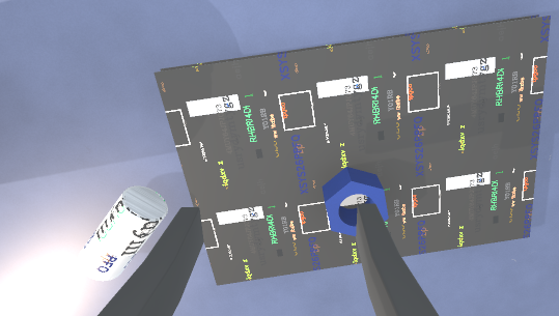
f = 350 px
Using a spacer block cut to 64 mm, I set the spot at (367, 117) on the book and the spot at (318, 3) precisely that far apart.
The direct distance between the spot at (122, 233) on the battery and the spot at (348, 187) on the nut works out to 121 mm.
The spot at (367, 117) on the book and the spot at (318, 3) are 64 mm apart.
